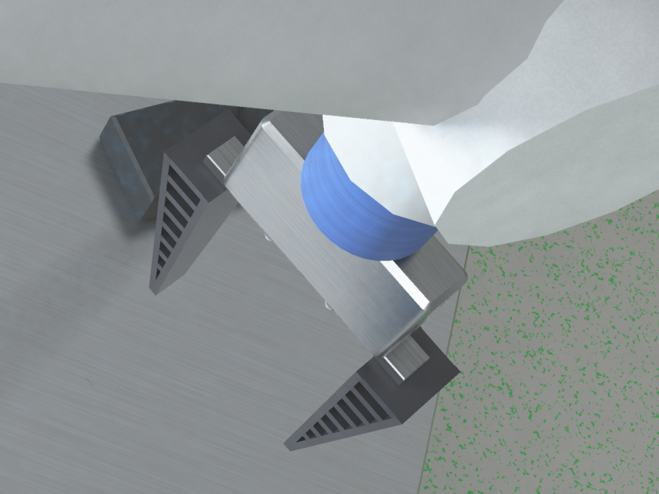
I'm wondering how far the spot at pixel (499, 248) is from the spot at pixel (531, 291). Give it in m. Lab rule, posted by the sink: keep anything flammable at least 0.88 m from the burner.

Measured in 3D, the distance from the spot at pixel (531, 291) to the spot at pixel (499, 248) is 0.067 m.

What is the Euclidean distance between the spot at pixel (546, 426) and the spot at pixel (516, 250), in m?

The 3D distance between the spot at pixel (546, 426) and the spot at pixel (516, 250) comes to 0.233 m.

